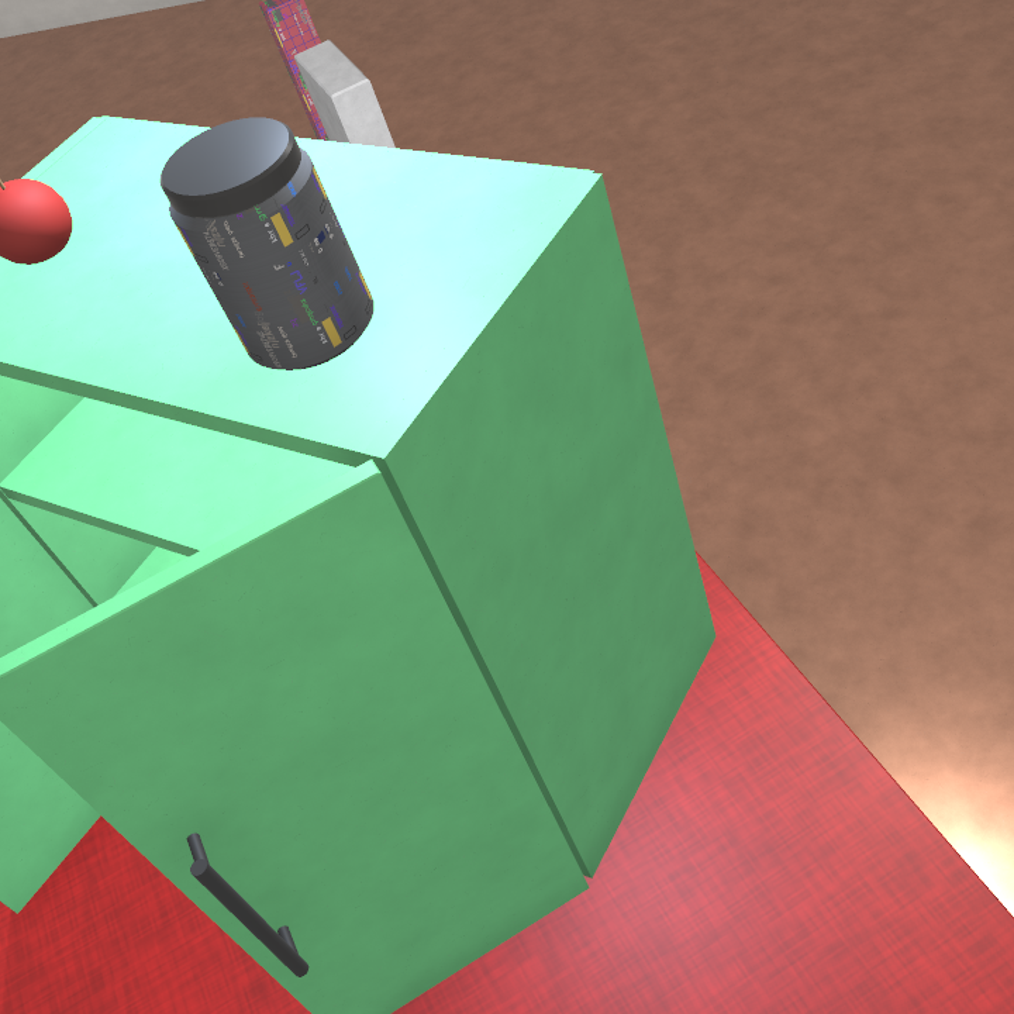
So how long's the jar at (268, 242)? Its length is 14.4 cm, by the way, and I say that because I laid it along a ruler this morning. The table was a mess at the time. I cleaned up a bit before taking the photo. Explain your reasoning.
True size ≈ 14.4 cm (given)
So the length is 14.4 cm.
